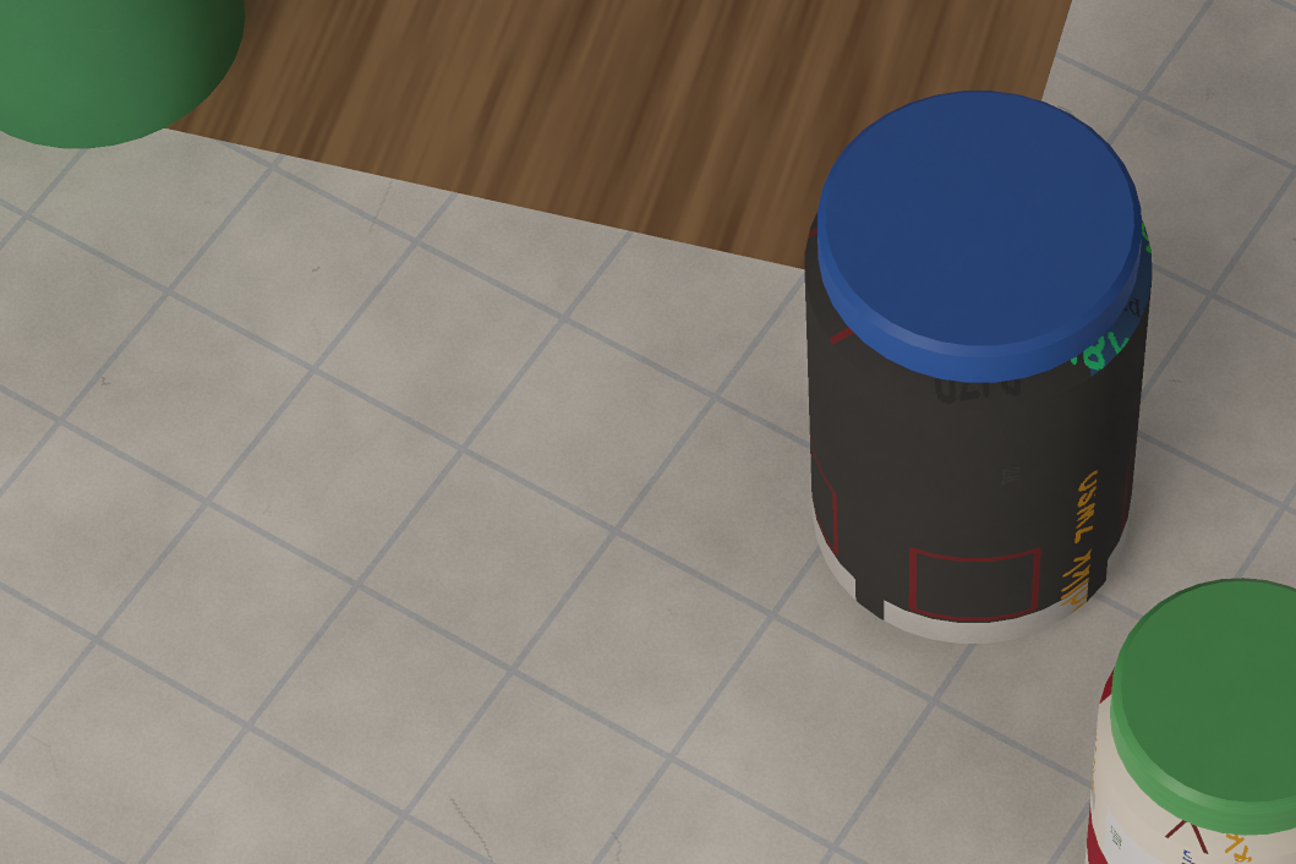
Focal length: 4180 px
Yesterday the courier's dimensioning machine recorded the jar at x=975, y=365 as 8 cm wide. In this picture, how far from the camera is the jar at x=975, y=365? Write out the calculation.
True size = 8.0 cm (as stated)
Opposite edges: (808, 367), (1143, 367)
Size in pixels = 1143 - 808 = 335 px
Depth = focal length * true size / size in pixels = 4180 * 8.0 / 335 = 99.8 cm
